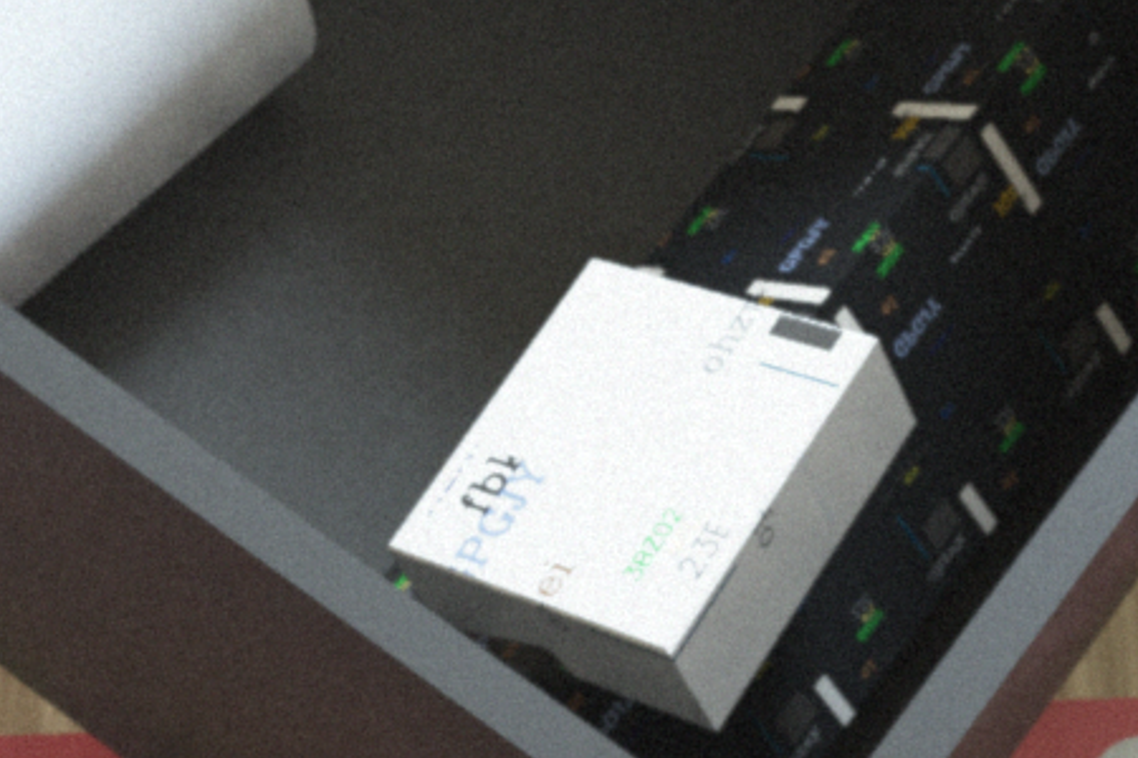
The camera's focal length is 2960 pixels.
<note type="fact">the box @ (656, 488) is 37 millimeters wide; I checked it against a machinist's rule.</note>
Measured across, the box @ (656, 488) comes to 37 millimeters.
